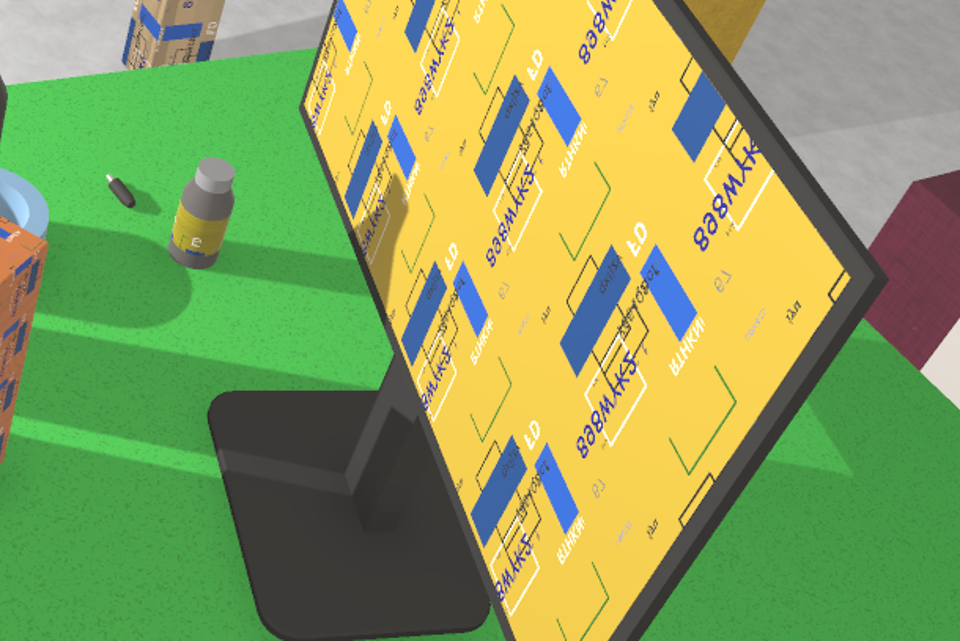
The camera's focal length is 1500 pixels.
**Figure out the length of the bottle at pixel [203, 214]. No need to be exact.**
9 centimeters

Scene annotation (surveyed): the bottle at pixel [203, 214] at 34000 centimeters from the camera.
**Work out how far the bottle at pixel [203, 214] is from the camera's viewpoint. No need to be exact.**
About 120 centimeters, going by the photo. Is 34000 centimeters a typo?

